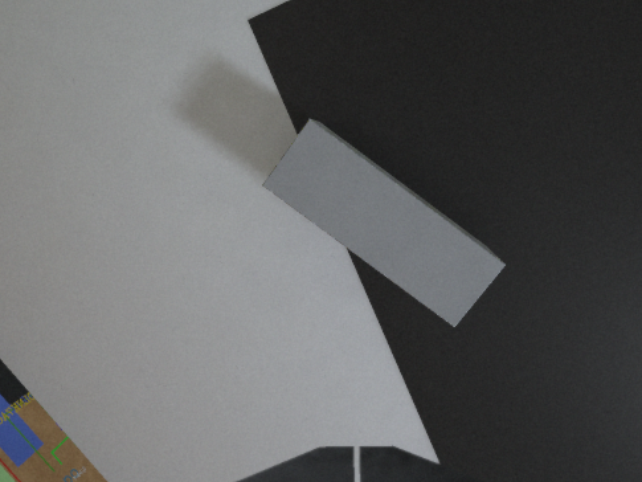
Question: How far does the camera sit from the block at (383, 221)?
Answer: 316 millimeters or so.

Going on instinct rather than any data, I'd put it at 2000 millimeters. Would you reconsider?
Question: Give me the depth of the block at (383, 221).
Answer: 316 millimeters from the camera.

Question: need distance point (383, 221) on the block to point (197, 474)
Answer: approx 271 millimeters

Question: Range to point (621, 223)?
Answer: About 357 millimeters.

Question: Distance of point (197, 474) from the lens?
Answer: Depth: 433 millimeters.

